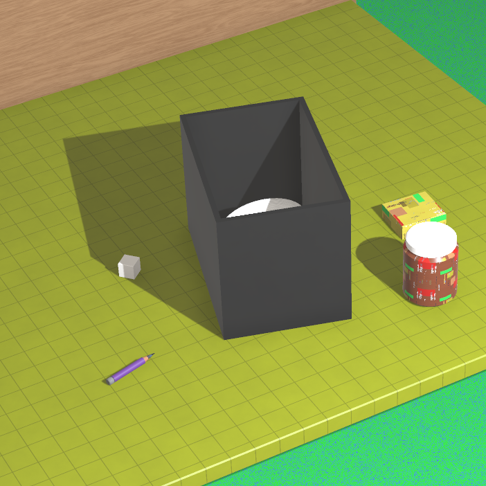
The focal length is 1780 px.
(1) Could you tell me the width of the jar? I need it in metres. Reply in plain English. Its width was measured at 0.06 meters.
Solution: Using the given value, 0.06 meters.
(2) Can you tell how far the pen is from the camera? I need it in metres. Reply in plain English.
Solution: The depth is 1.92 meters.
